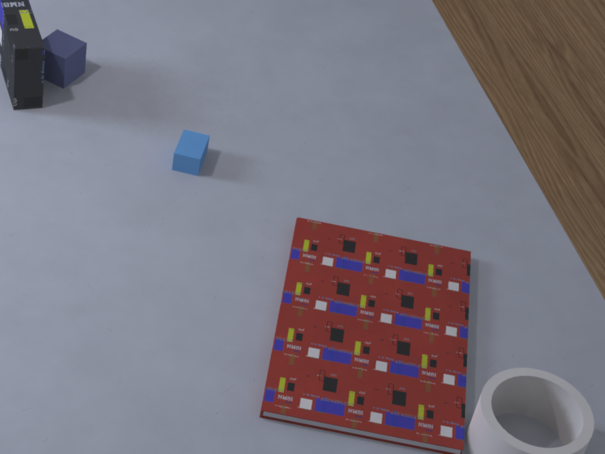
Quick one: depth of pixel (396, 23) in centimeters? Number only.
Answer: 161.3
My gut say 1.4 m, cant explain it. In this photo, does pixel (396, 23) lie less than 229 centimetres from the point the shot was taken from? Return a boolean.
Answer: True
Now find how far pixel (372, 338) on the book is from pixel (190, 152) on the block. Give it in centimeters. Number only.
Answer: 27.3
